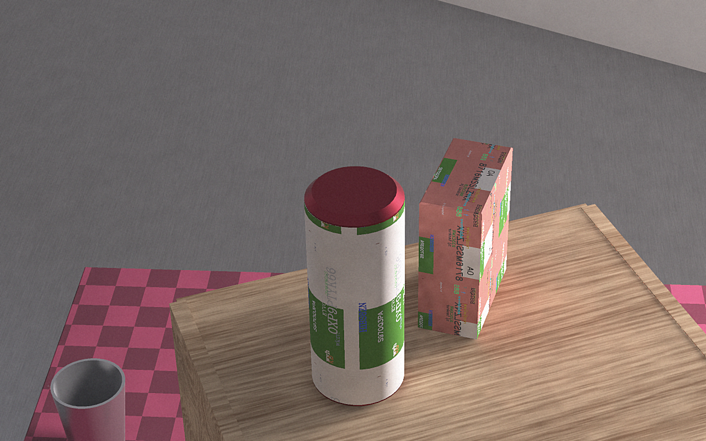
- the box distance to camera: 83.6 cm
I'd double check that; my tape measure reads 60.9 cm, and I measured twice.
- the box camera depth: 60.9 cm
